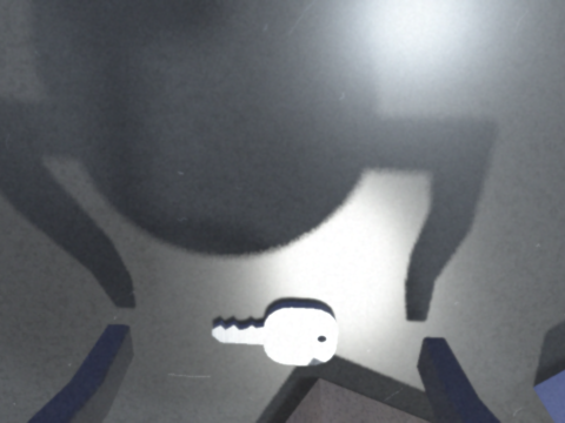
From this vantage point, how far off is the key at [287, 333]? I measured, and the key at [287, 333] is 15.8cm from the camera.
According to the information above, 15.8cm.

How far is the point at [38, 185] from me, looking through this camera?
13.8cm from the camera.

